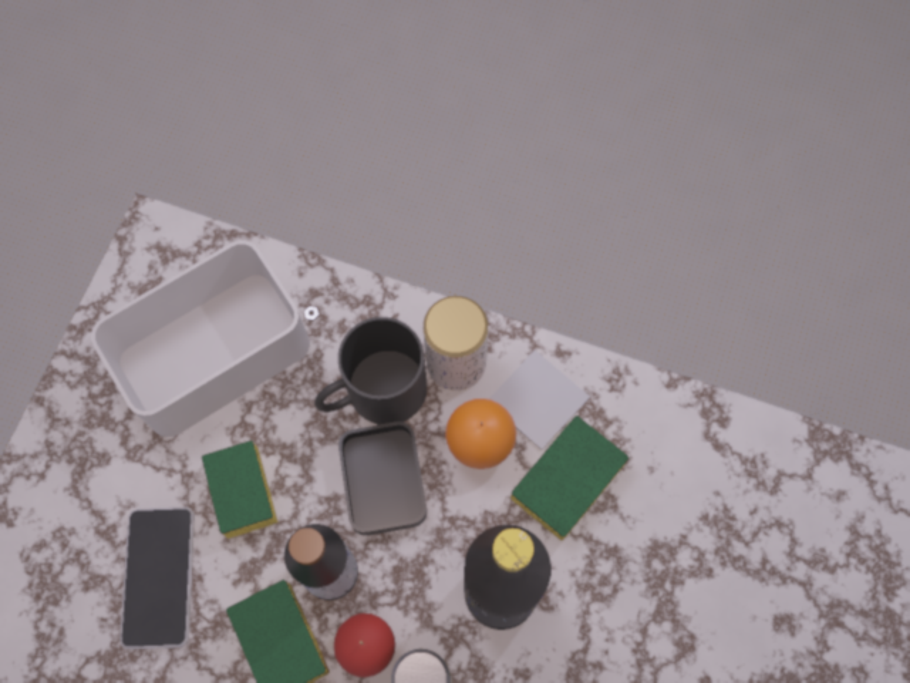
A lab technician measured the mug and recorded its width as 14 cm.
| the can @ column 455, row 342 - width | 8.6 cm |
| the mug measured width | 14 cm |
